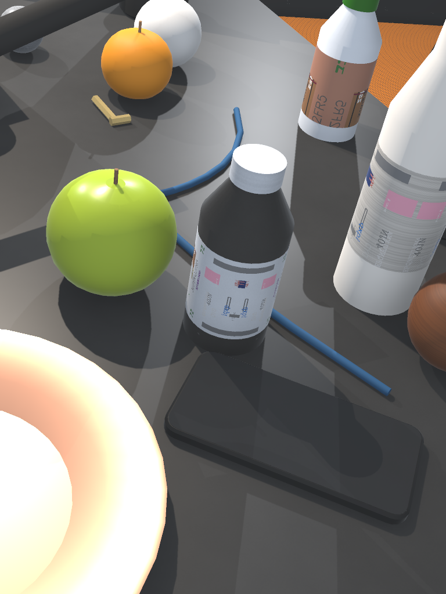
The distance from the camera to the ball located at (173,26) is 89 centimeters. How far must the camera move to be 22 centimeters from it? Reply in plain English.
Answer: That comes to 67 centimeters.
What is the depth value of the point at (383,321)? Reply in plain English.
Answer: The depth of the point at (383,321) is 65 centimeters.
